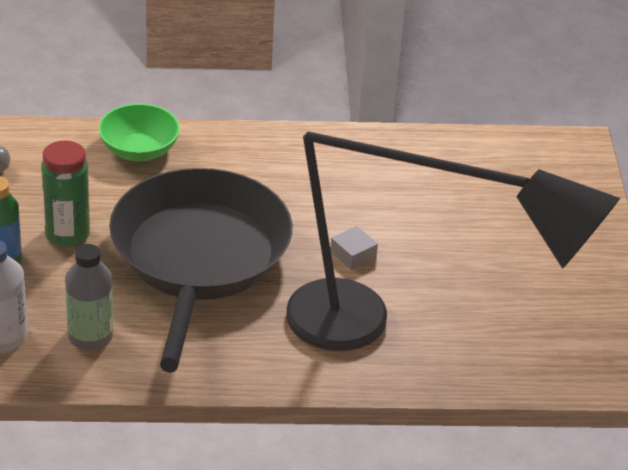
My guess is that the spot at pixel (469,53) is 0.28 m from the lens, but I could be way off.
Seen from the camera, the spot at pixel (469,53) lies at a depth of 4.27 m.
